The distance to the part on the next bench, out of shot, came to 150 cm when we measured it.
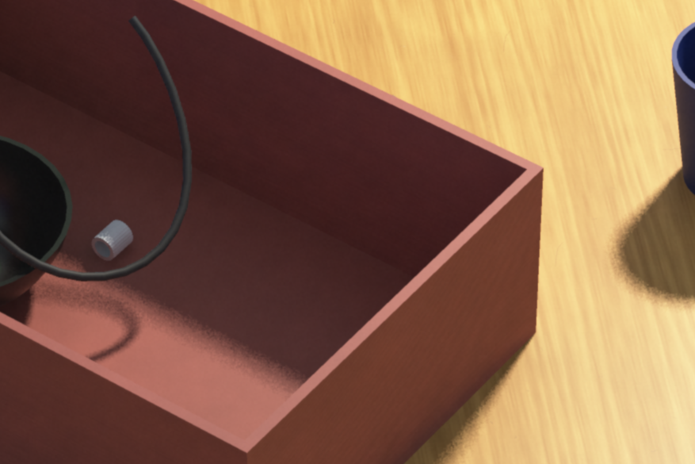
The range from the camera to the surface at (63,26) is 262 cm.
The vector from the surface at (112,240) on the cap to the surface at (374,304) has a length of 15 cm.
